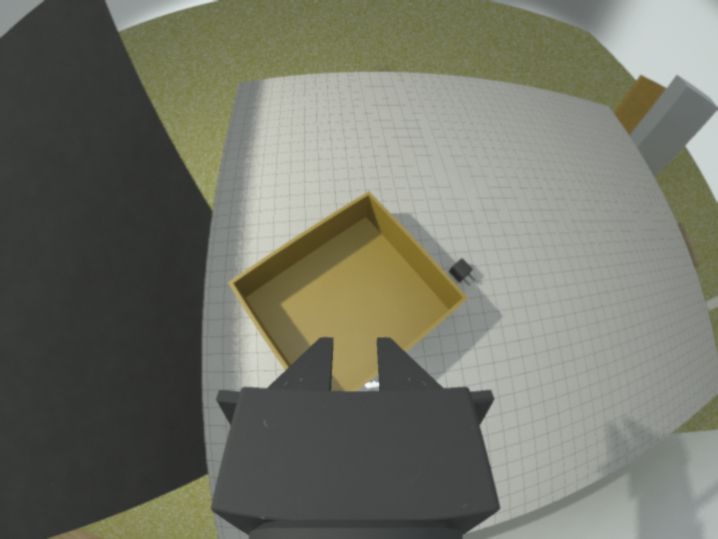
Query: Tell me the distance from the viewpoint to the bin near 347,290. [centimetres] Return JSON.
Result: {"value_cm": 48.8}
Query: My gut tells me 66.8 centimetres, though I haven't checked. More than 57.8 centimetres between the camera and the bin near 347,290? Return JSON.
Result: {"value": false}
